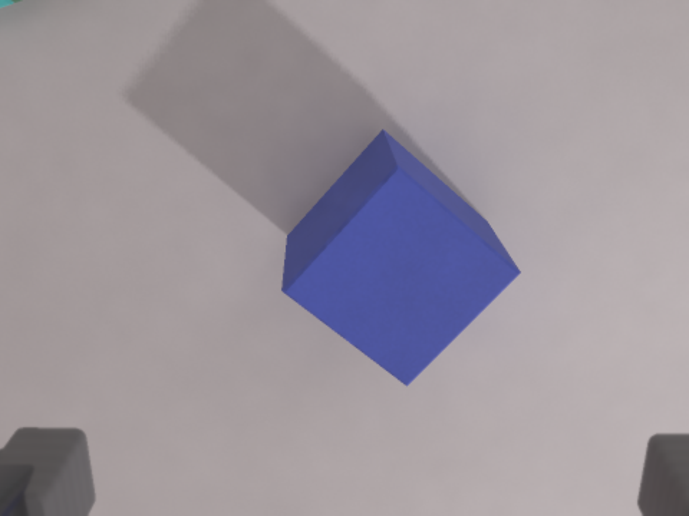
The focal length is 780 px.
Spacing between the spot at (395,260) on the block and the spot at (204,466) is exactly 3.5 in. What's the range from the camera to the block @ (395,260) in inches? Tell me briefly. 5.8 in from the camera.
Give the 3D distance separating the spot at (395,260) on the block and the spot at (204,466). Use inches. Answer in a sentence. It's 3.5 in, as stated.
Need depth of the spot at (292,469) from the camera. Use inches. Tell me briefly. 8 in.
